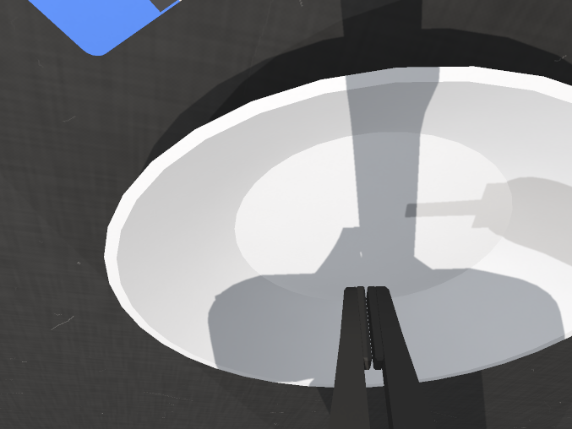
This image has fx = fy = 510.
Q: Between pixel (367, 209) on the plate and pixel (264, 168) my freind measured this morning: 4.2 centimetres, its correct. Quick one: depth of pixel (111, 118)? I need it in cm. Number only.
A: 15.2
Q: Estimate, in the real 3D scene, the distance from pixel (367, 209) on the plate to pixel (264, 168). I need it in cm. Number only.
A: 4.2
